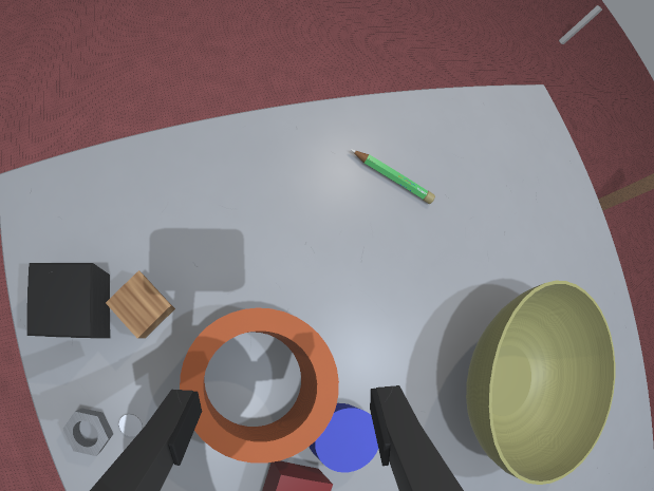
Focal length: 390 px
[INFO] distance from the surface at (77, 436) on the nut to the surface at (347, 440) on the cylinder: 8.1 inches
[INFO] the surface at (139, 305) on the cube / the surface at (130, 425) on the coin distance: 3.9 inches
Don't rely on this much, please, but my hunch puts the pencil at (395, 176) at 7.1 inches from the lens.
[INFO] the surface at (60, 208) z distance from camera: 10.5 inches
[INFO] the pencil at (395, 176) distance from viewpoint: 14 inches
